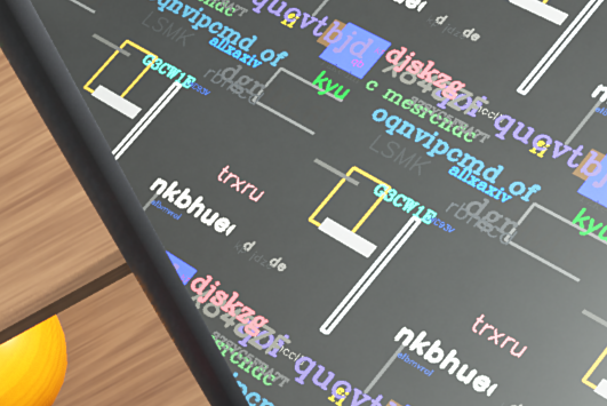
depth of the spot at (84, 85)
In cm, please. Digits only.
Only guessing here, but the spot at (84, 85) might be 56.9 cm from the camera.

89.1

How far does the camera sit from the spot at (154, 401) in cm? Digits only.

77.3

